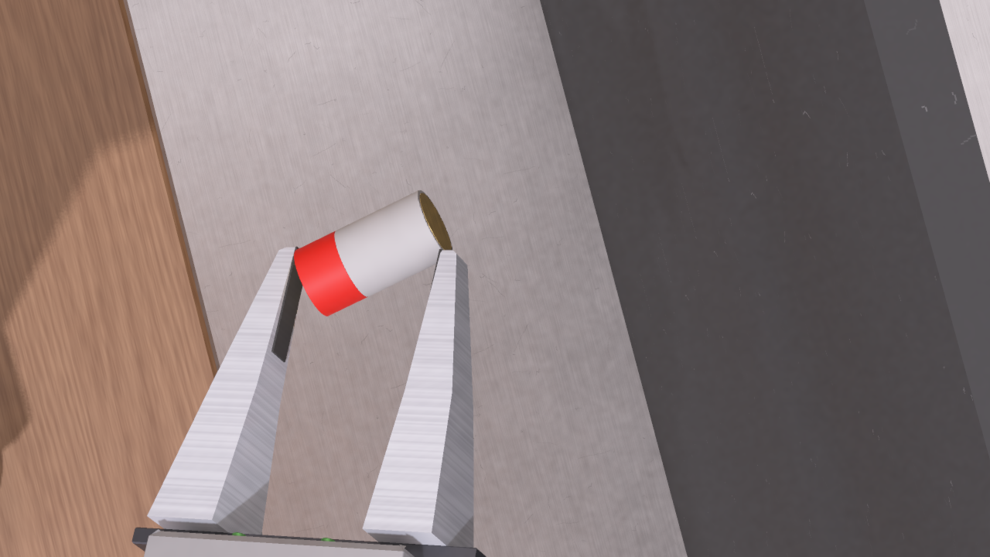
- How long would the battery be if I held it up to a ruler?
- Around 54 mm long.
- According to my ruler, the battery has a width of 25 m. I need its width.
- I think there's been a mix-up: it looks like 25 mm, not 25 m.
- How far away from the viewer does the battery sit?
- It's about 1188 mm away.
